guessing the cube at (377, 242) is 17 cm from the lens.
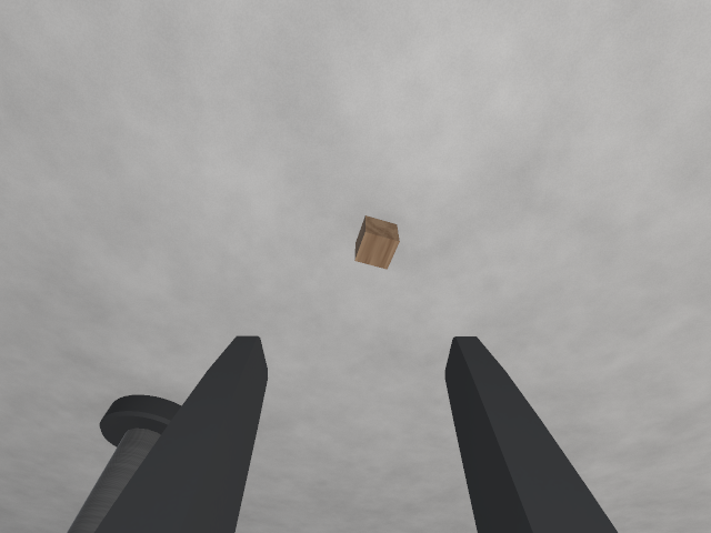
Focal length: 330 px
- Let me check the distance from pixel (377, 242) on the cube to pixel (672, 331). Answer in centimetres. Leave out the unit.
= 25
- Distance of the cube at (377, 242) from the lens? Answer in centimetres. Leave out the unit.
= 19.4
